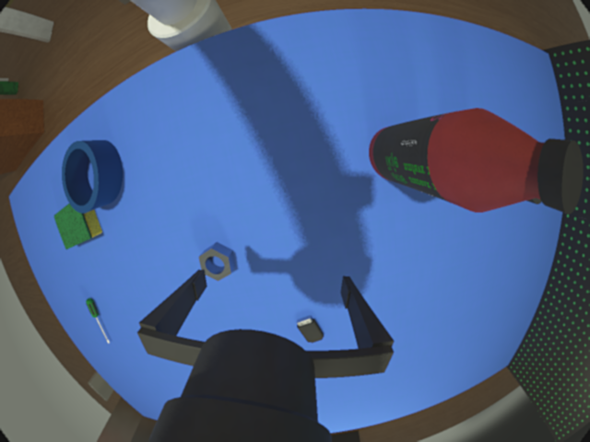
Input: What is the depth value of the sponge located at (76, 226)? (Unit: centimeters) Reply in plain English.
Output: I'd say 22.8 cm.
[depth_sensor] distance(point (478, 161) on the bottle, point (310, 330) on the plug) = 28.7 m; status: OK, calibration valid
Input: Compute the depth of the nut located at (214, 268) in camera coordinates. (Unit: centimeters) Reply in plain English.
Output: Estimated at 26.4 cm.
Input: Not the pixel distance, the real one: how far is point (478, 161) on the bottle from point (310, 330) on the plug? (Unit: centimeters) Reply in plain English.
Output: 28.7 m can't be right. It looks like about 28.7 cm.
